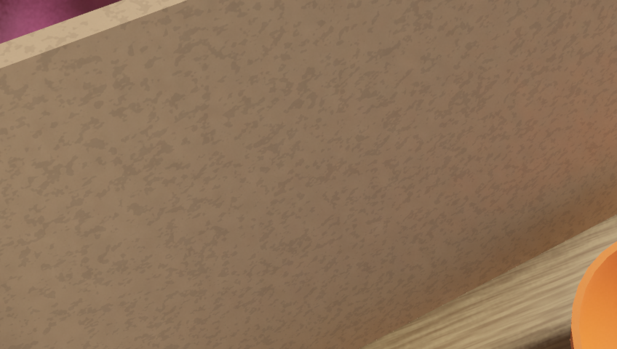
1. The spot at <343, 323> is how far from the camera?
about 39.5 centimeters
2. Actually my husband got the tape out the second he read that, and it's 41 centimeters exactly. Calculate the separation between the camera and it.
41 centimeters
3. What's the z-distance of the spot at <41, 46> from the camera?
about 22.8 centimeters
